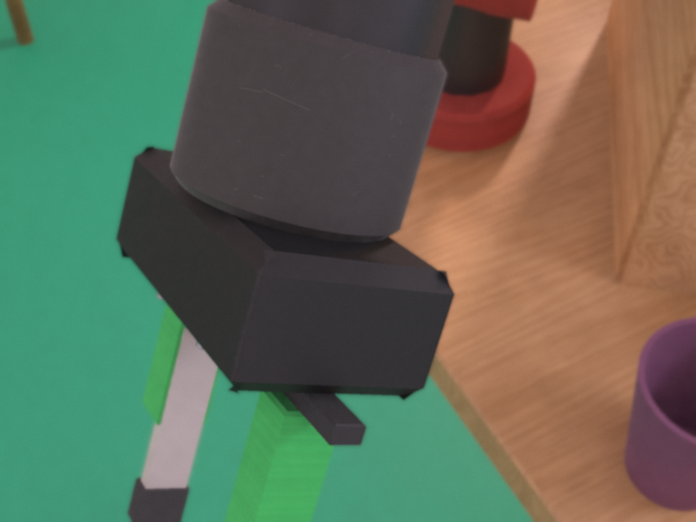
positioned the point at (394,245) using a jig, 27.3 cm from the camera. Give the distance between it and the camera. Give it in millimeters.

273 millimetres

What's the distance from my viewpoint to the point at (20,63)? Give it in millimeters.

1690 millimetres

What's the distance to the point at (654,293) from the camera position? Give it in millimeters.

610 millimetres

